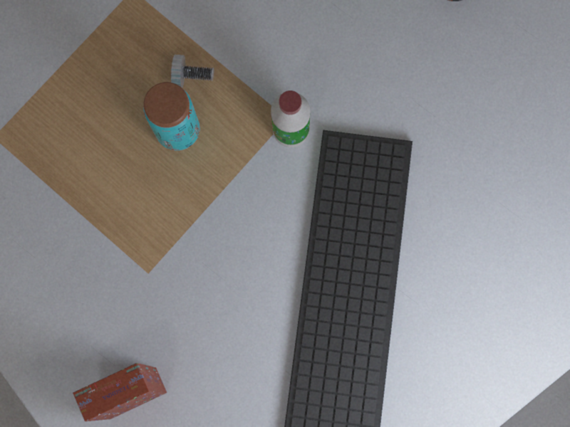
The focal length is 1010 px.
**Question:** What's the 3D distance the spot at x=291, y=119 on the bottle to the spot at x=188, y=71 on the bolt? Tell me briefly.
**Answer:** roughly 0.6 ft

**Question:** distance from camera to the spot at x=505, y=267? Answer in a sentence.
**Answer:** The camera is 4.7 ft from the spot at x=505, y=267.

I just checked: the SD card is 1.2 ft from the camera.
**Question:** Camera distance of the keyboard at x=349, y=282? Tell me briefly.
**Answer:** 4.6 ft, roughly.

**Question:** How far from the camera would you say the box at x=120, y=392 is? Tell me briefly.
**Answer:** Depth: 4 ft.

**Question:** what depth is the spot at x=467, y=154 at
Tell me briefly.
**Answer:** Looks like 4.8 ft.

